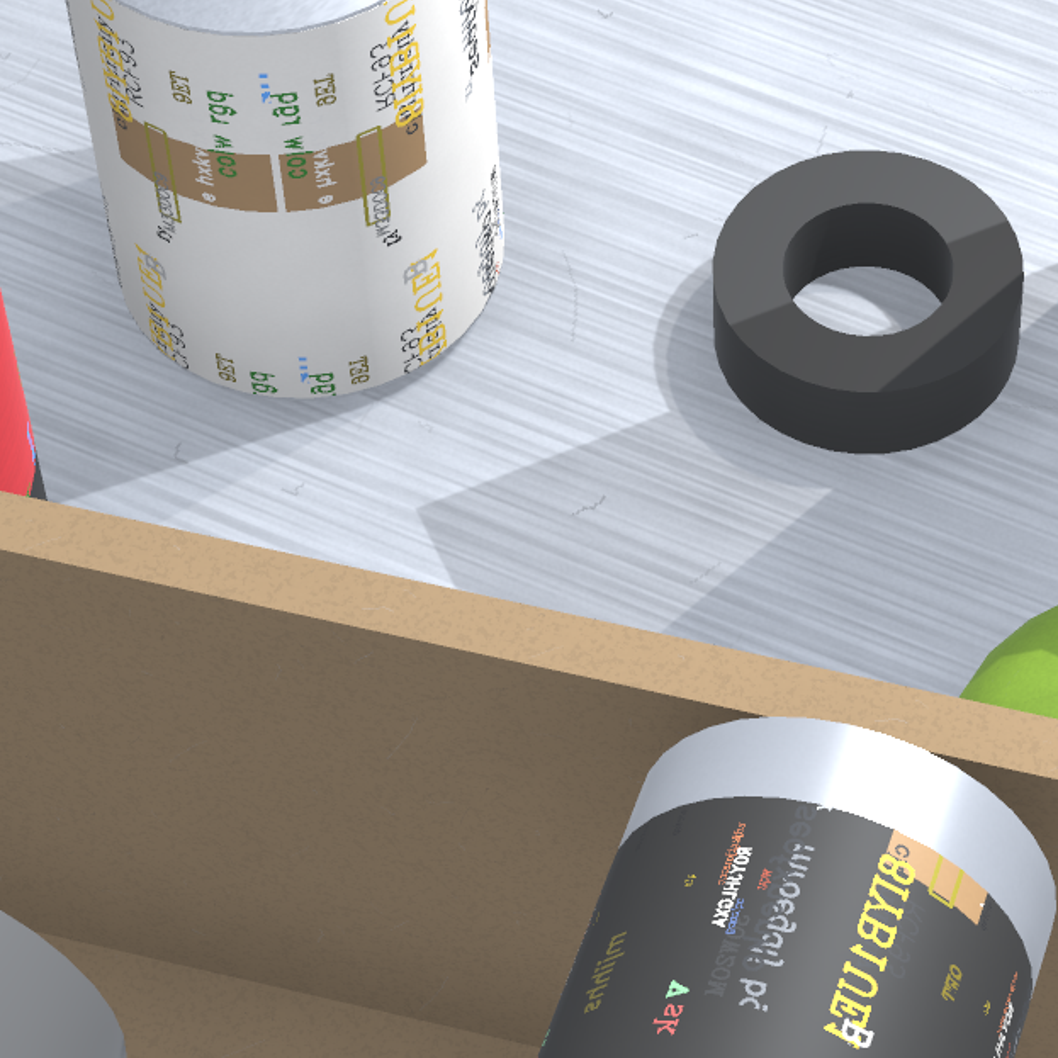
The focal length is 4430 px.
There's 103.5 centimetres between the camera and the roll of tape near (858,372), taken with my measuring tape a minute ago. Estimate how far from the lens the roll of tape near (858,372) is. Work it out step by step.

Depth ≈ 103.5 cm (as stated)
There's nothing to calculate: the depth is 103.5 cm.
